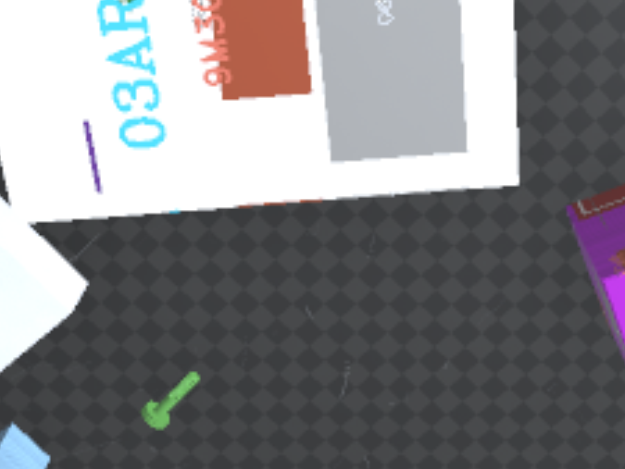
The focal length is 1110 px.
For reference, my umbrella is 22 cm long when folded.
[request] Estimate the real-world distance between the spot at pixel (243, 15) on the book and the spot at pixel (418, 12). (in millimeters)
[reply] 56
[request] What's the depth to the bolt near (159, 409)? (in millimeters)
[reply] 444
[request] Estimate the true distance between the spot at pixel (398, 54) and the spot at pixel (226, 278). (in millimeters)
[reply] 120
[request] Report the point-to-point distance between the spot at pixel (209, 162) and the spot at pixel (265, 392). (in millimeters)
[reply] 114
